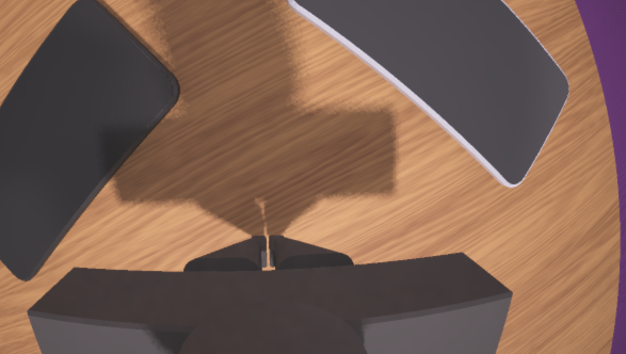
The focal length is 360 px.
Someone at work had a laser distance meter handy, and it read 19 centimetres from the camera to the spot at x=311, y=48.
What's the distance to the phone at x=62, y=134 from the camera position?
17 centimetres
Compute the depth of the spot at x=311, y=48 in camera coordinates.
19 centimetres
